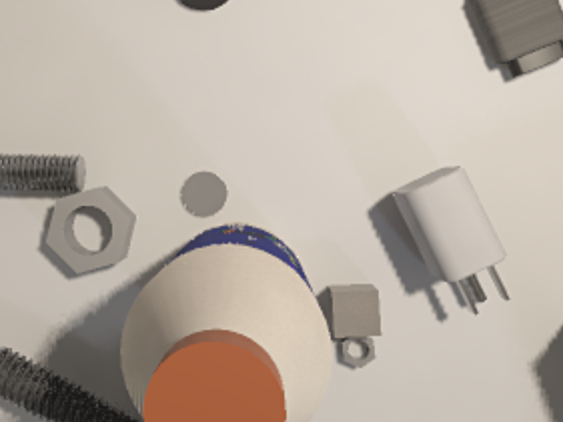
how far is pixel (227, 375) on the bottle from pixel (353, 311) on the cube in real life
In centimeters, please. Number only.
15.7

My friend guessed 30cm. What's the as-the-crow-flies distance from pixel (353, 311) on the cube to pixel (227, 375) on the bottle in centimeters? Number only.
15.7

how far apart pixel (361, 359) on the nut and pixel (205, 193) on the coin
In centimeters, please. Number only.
9.5

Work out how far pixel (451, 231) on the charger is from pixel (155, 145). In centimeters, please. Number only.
12.5

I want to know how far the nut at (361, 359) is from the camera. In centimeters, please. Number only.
33

